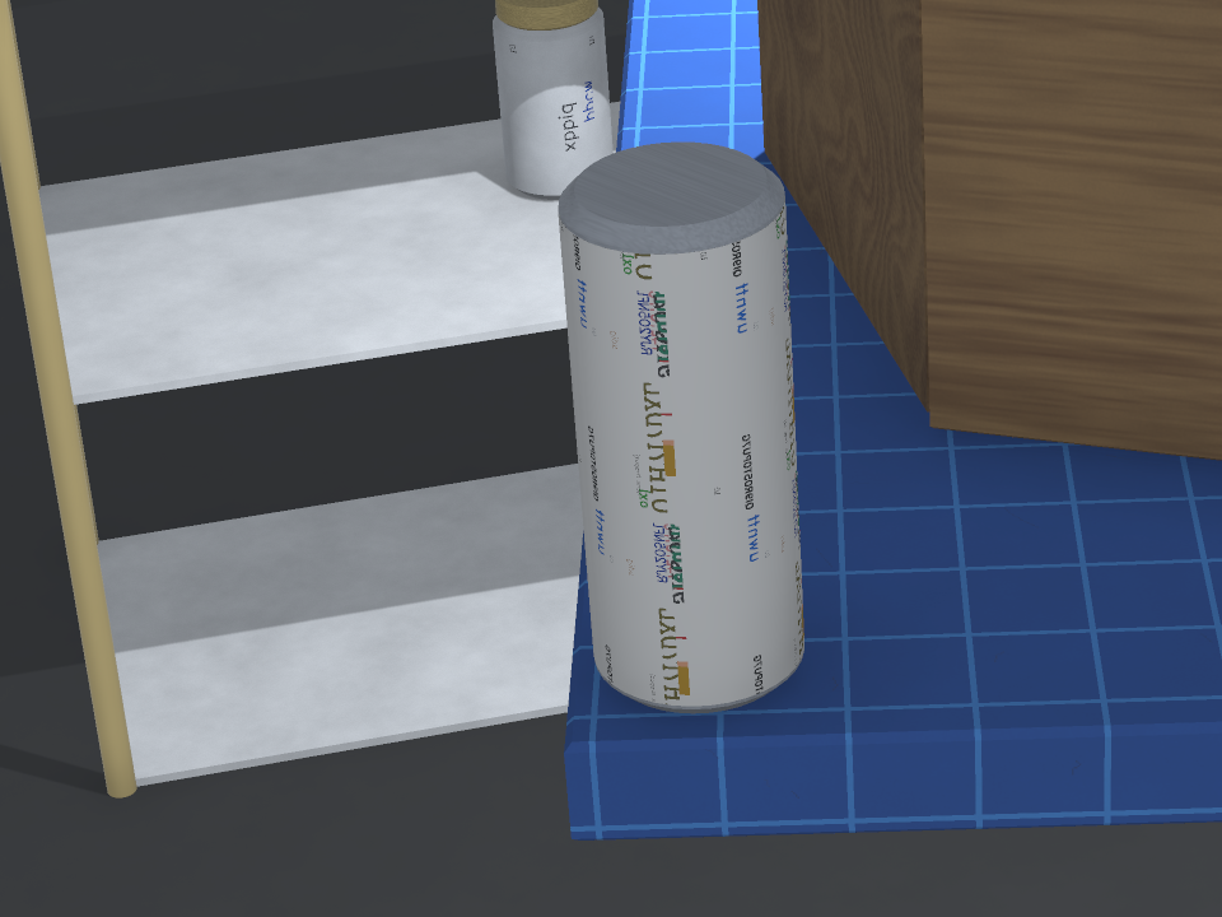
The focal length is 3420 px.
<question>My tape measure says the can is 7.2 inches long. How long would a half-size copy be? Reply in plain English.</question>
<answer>It works out to 3.6 inches.</answer>
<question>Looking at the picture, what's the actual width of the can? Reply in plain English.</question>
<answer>2.7 inches wide.</answer>
